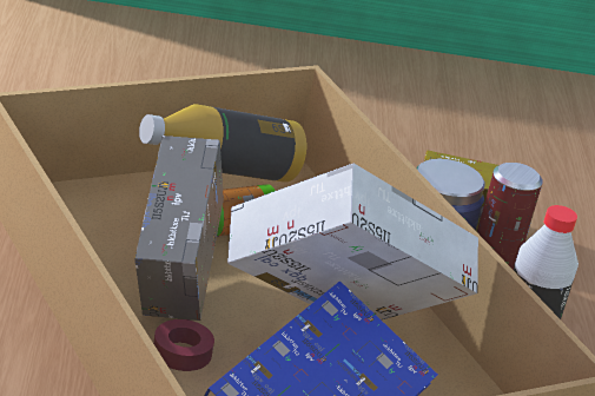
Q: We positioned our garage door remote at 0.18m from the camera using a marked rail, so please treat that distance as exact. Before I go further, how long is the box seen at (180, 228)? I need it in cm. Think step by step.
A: Distance from the camera ≈ 163.4 cm
Edge pixels: (162, 316), (196, 138)
Size in pixels = sqrt((196 - 162)^2 + (316 - 138)^2) = 181 px
Focal length ≈ 1610 px
Actual size = distance from the camera * size in pixels / focal length = 163.4 * 181 / 1610 = 18.4 cm
